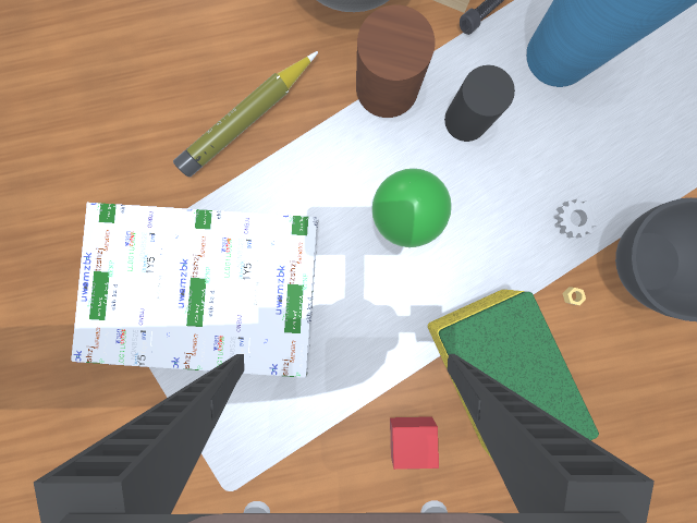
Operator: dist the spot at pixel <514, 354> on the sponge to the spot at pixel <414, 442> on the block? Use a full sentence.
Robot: The spot at pixel <514, 354> on the sponge and the spot at pixel <414, 442> on the block are 9.9 centimeters apart.
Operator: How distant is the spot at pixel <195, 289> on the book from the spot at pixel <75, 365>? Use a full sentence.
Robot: From the spot at pixel <195, 289> on the book to the spot at pixel <75, 365> it is 12.2 centimeters.
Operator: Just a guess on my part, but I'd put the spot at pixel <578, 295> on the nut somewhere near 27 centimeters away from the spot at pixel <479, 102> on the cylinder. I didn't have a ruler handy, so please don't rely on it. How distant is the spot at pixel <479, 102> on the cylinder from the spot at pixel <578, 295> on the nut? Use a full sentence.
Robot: Going straight from the spot at pixel <578, 295> on the nut to the spot at pixel <479, 102> on the cylinder covers 17.1 centimeters.
